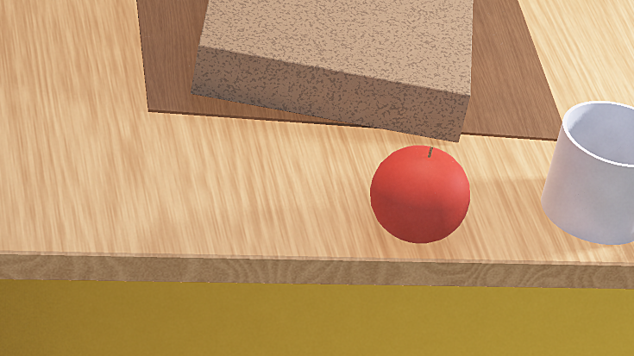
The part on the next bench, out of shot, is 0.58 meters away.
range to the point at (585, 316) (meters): 2.72
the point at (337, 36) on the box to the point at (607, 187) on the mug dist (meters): 0.27
